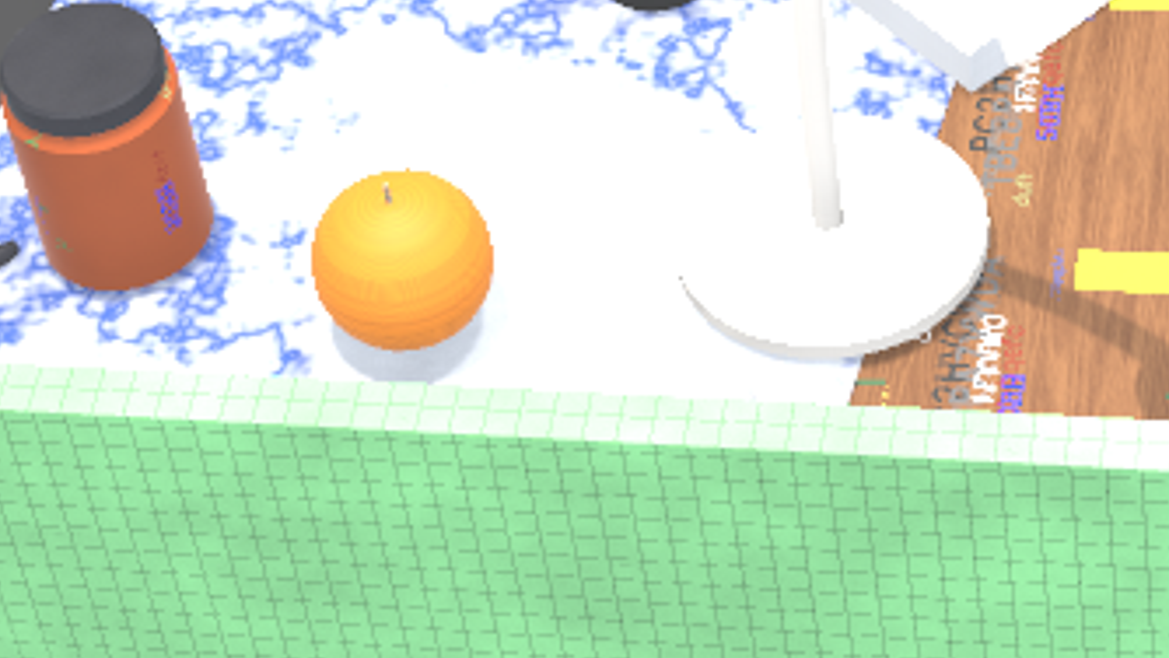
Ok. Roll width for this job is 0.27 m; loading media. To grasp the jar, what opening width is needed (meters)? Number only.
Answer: 0.07
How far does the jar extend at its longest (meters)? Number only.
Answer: 0.12
